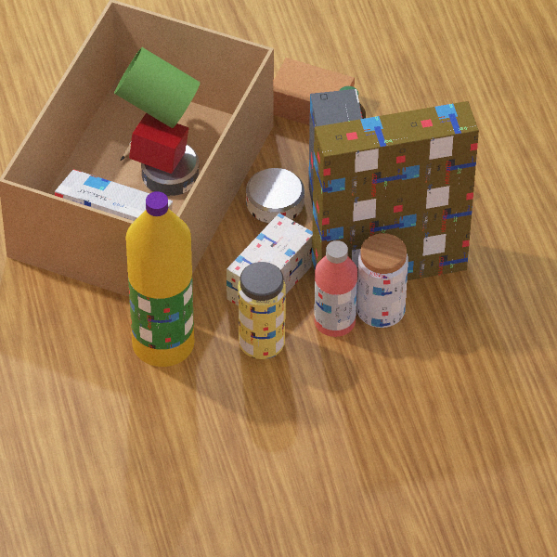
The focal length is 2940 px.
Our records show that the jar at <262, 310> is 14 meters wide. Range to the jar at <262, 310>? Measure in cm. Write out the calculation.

14 meters can't be right, so I'll go by the picture.
True span: about 6.3 cm
Edges: (239, 310), (284, 310)
Span in pixels = 284 - 239 = 45 px
Depth = focal length * true span / span in pixels = 2940 * 6.3 / 45 = 411.6 cm
